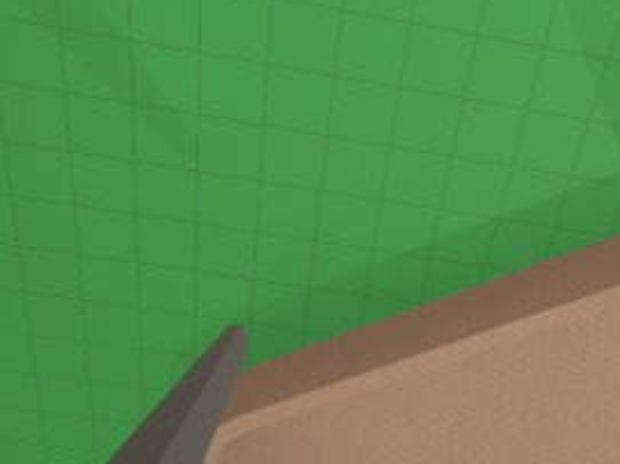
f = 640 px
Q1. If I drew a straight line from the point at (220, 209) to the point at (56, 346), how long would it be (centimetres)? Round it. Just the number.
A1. 6

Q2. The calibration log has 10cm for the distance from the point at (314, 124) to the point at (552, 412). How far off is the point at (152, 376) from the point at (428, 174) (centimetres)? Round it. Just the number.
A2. 9

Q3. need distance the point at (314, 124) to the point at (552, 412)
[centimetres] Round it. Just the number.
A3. 10

